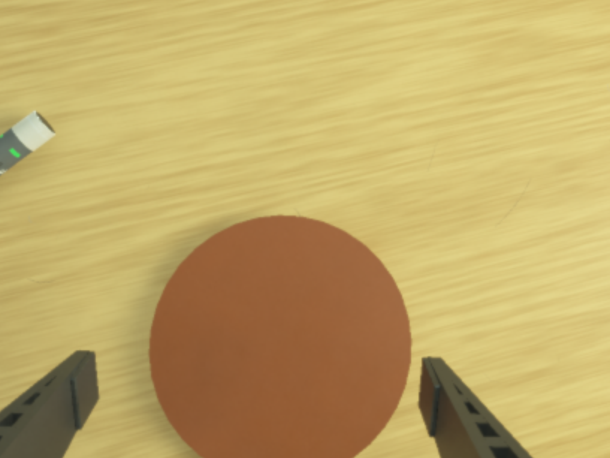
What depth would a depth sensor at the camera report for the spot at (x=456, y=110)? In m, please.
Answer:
0.207 m
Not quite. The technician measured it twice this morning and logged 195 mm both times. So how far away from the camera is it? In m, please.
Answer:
0.195 m
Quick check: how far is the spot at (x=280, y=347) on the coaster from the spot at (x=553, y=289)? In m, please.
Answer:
0.102 m
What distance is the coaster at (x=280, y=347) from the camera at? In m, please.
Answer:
0.184 m
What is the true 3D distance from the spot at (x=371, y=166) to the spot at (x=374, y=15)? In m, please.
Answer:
0.055 m
